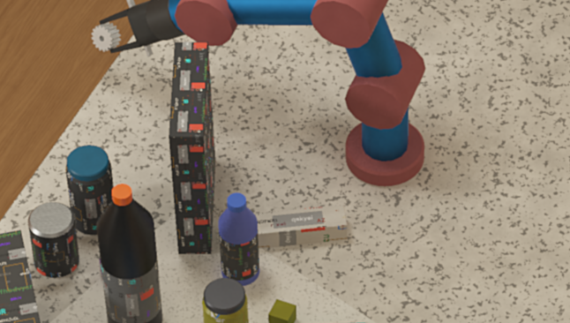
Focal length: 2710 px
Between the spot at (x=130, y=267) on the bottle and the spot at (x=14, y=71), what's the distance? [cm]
Approx. 161 centimeters
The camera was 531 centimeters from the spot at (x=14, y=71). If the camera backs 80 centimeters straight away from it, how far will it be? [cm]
611 centimeters
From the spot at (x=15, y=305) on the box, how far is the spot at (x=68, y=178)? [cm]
Approx. 27 centimeters
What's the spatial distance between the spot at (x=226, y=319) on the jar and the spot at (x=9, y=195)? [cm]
Approx. 130 centimeters
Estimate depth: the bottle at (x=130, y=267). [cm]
Approx. 387 centimeters
